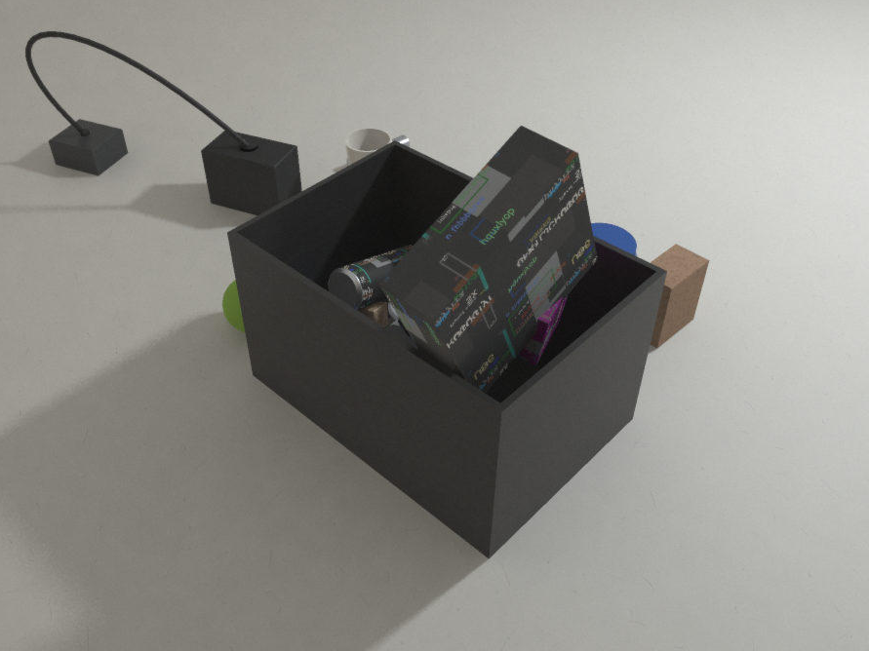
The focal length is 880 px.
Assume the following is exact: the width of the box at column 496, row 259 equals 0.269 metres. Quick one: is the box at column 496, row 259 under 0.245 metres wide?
no

